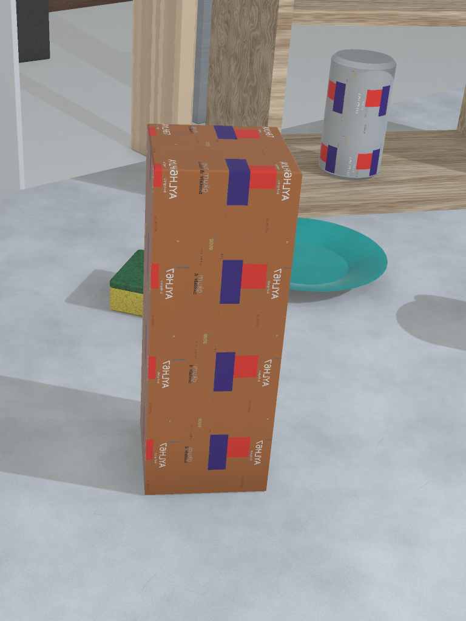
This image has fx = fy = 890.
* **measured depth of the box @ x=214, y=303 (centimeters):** 45.1
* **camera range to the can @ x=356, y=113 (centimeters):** 89.7
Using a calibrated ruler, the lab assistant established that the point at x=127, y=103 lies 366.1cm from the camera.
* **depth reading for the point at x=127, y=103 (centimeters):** 366.1
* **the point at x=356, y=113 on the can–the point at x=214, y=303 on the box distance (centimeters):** 54.9
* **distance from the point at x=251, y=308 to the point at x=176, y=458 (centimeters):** 11.1
